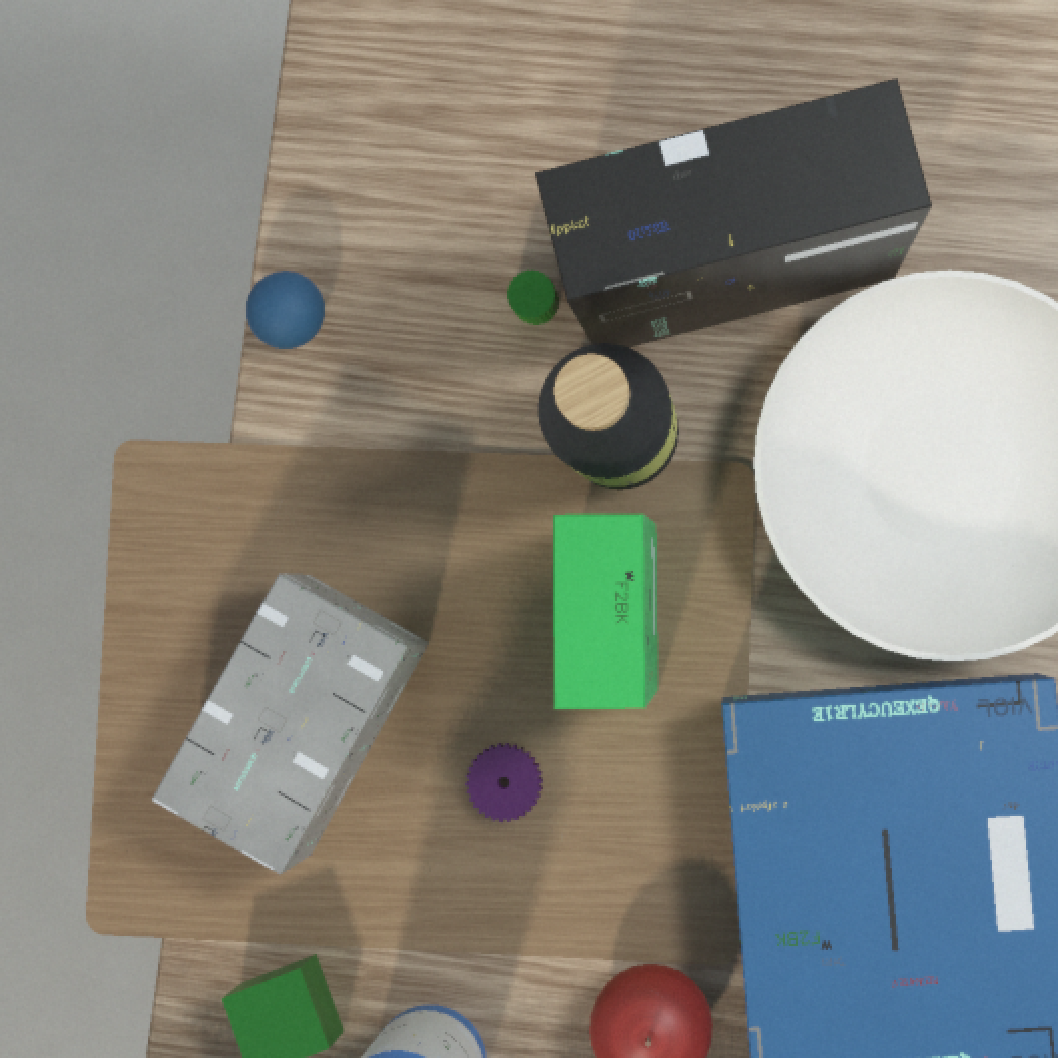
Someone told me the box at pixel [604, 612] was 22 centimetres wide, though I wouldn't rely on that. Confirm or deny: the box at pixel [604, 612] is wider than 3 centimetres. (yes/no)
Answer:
Yes
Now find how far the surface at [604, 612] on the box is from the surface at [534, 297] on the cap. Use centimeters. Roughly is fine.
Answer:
21
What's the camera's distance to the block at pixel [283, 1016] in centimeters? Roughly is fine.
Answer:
105
